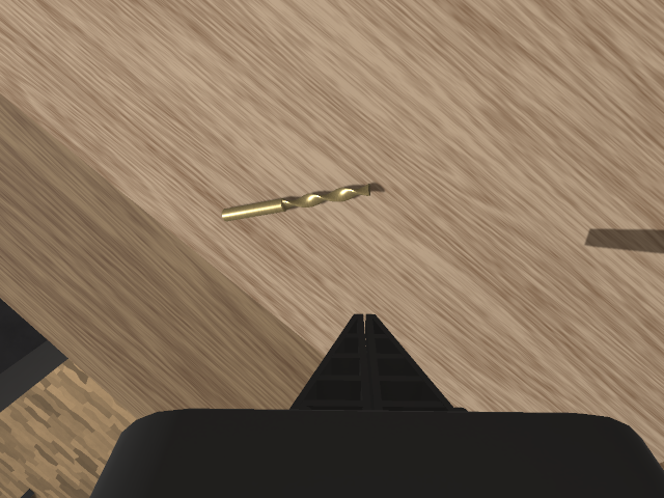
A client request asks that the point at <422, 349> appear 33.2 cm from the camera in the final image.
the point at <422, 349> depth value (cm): 25.1
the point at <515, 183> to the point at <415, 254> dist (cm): 5.6
